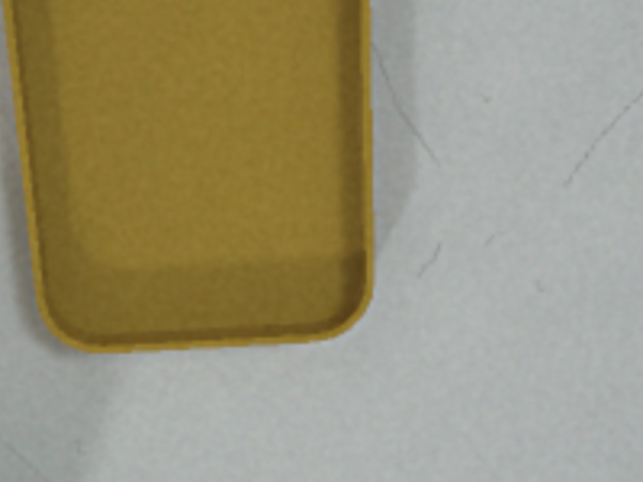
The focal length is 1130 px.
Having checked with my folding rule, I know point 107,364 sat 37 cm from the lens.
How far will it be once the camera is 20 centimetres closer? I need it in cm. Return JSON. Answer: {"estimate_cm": 17}
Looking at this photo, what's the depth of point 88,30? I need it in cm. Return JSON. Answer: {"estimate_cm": 33.6}
